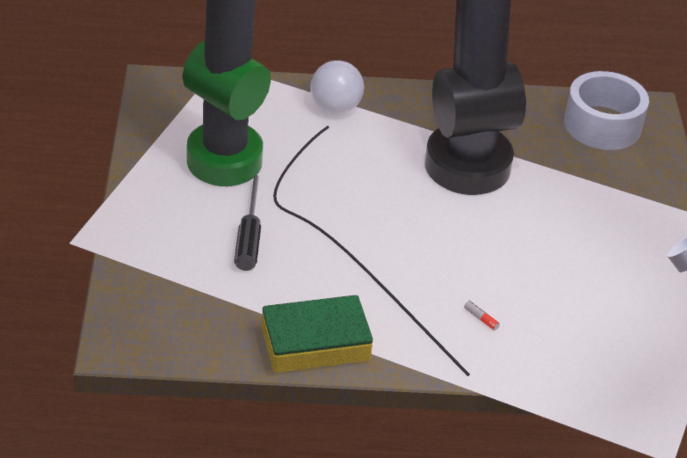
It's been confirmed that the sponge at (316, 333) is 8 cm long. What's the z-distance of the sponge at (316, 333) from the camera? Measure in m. 1.15 m
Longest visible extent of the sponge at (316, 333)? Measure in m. 0.08 m
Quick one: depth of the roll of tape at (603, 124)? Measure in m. 1.35 m
